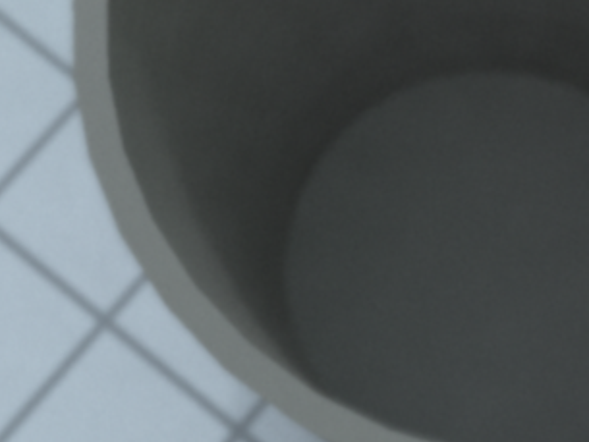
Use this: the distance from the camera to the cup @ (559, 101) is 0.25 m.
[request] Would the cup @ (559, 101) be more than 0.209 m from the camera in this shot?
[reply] Yes.
